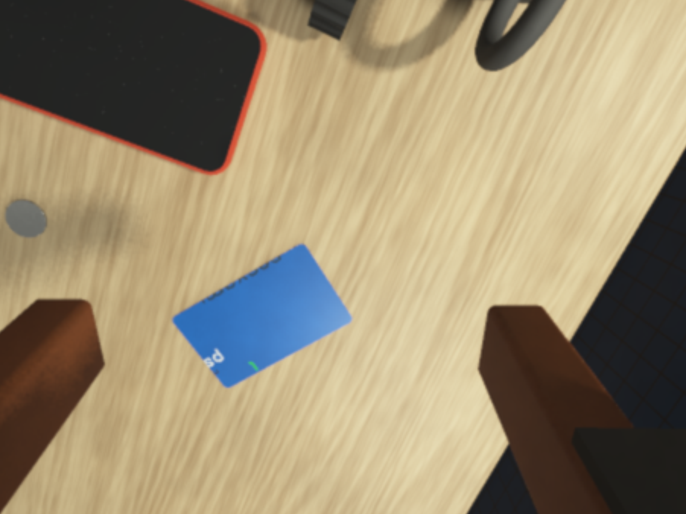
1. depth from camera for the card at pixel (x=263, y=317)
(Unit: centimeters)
approx. 26.8 centimeters
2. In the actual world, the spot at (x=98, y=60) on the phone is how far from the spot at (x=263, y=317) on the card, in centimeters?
approx. 14.7 centimeters
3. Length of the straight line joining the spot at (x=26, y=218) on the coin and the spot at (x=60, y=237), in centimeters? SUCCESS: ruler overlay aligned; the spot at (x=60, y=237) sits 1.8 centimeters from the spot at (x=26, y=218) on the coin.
1.8 centimeters
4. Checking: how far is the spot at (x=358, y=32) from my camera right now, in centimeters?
approx. 22.9 centimeters
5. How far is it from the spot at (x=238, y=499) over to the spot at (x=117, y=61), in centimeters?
approx. 27.1 centimeters
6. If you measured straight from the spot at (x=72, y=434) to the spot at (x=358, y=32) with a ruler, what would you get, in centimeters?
approx. 28.4 centimeters
